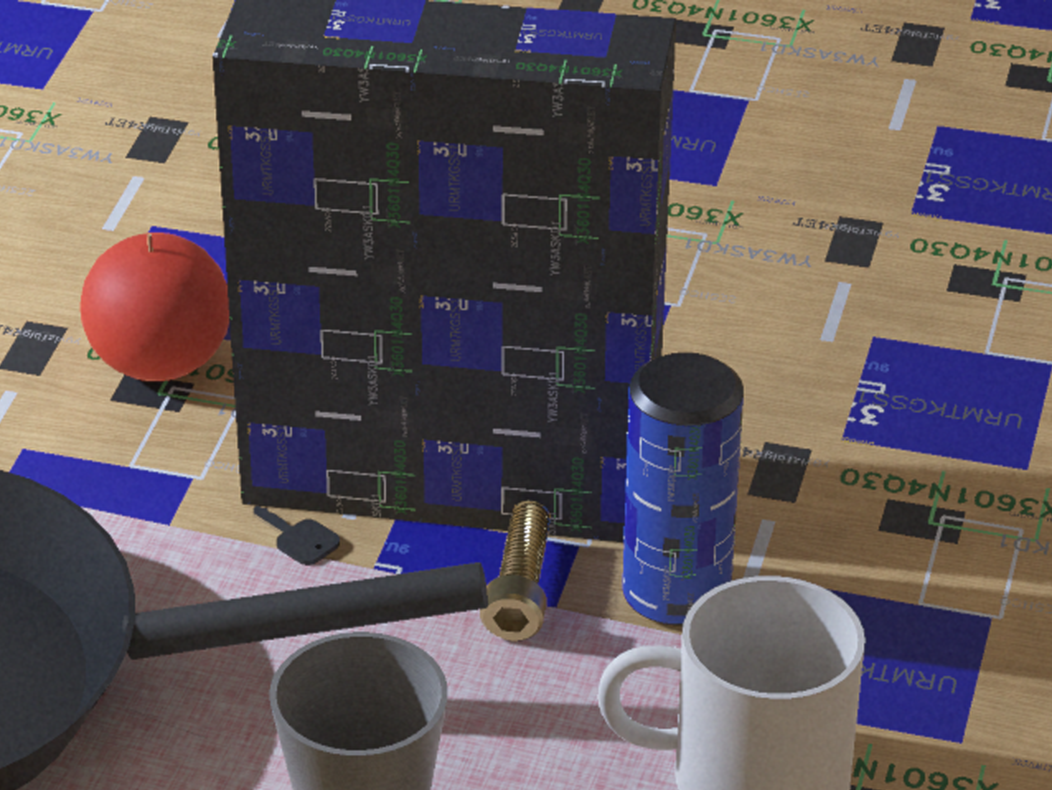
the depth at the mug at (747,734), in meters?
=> 1.49
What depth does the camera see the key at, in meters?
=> 1.69
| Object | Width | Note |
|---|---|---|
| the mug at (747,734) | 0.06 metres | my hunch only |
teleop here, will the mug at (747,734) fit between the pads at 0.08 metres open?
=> nope
